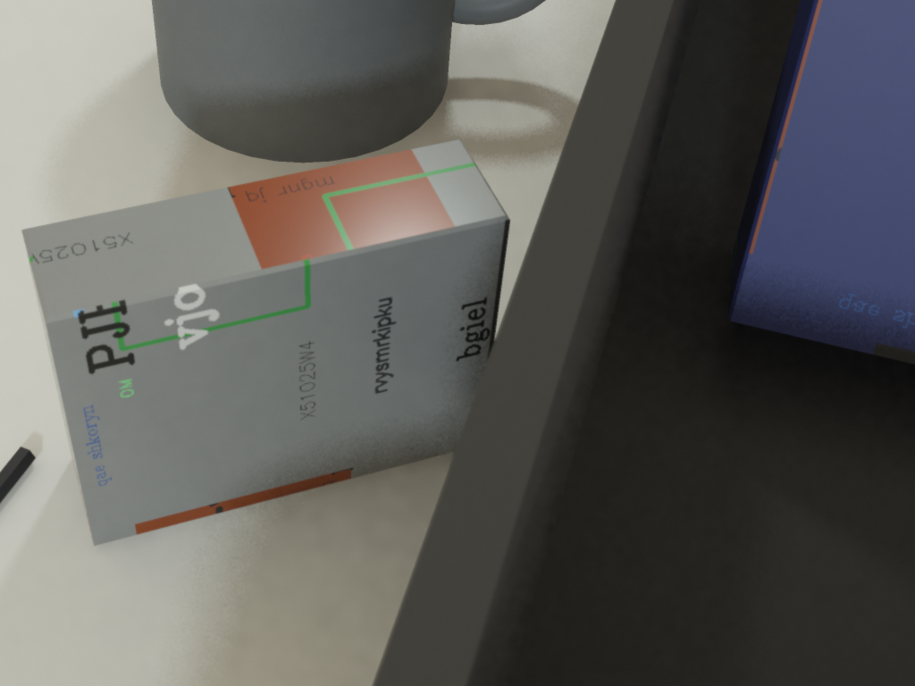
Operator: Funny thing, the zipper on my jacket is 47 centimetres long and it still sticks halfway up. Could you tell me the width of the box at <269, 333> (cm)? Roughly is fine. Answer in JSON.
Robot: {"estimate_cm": 9}
